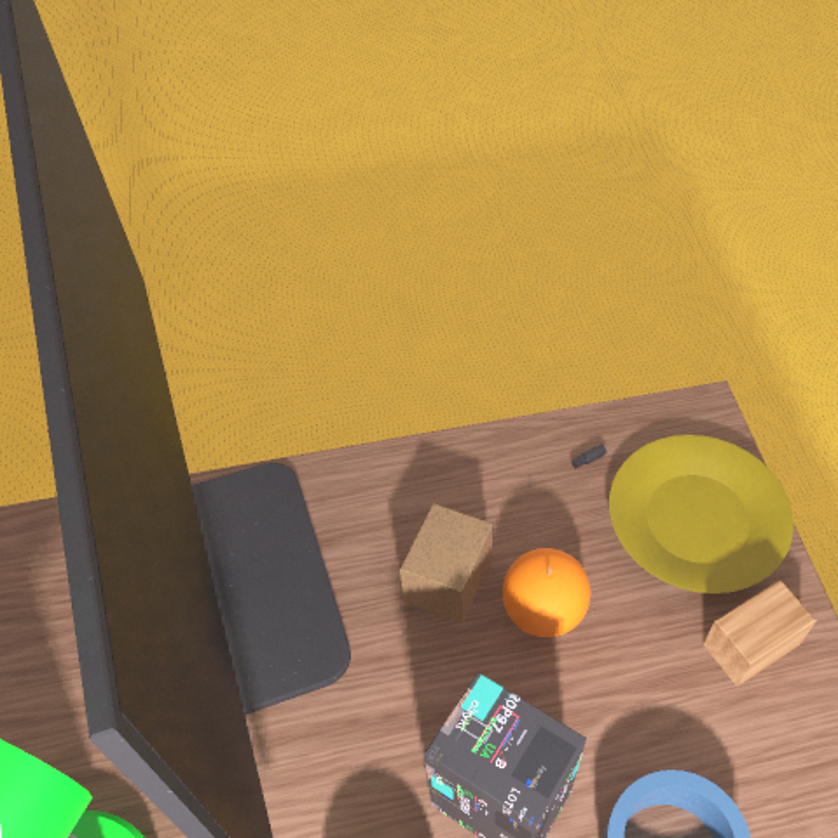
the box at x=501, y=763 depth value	60 cm.
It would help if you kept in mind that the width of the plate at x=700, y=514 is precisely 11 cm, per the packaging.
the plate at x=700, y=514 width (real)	11 cm.
